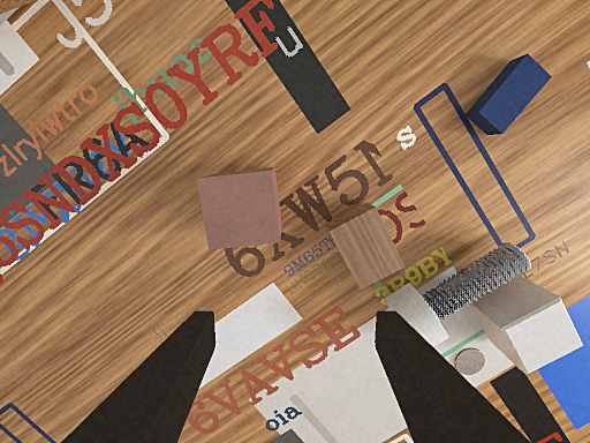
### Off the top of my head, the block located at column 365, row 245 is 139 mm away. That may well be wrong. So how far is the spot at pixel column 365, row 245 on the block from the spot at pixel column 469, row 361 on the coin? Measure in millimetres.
125 mm

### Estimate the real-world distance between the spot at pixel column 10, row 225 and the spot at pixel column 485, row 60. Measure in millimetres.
308 mm

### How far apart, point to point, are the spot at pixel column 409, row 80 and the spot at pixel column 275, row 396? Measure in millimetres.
231 mm

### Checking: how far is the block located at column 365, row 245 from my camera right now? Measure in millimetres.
183 mm

